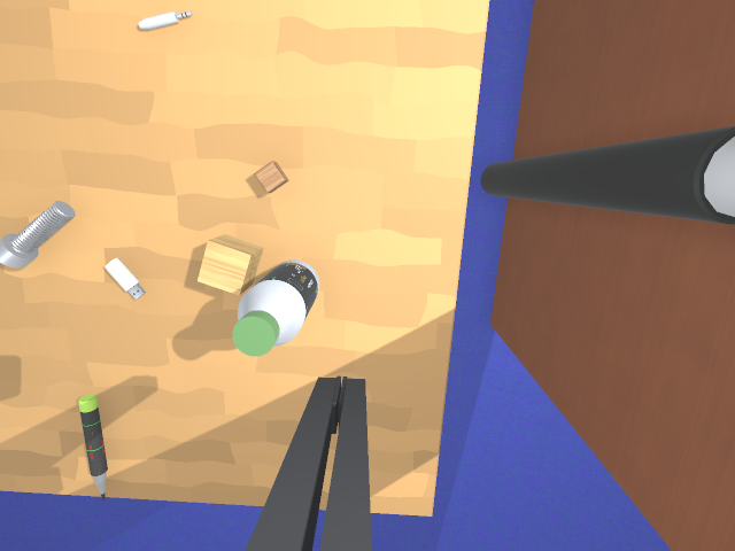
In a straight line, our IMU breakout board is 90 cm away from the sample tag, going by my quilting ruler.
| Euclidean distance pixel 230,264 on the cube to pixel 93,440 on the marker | 27.9 cm |
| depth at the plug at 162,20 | 34.3 cm |
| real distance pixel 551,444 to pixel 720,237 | 107.1 cm |
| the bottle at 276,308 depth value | 28.9 cm |
